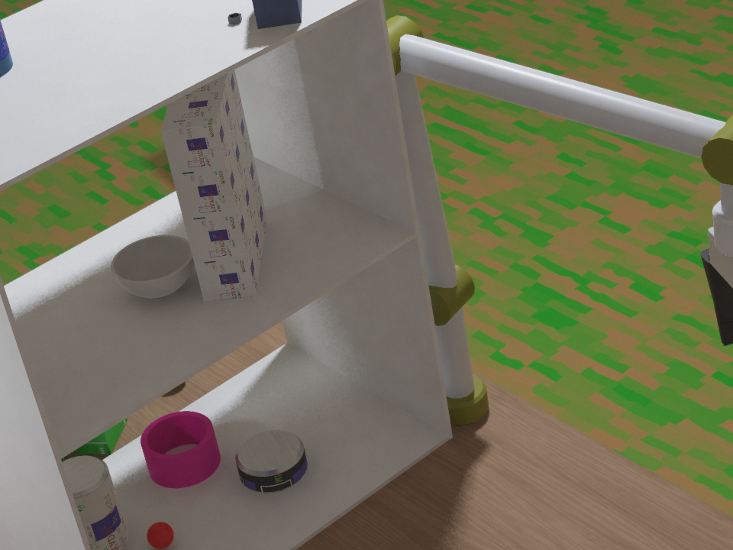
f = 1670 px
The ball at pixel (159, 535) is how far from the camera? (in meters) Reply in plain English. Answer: Relative to the camera, the ball at pixel (159, 535) sits at a depth of 1.96 meters.
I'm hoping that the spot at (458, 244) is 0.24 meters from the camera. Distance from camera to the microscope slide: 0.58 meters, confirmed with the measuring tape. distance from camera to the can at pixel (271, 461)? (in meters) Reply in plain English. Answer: Measured from the camera, the can at pixel (271, 461) is 2.02 meters away.
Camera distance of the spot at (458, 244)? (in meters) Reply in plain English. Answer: Measured from the camera, the spot at (458, 244) is 3.99 meters away.
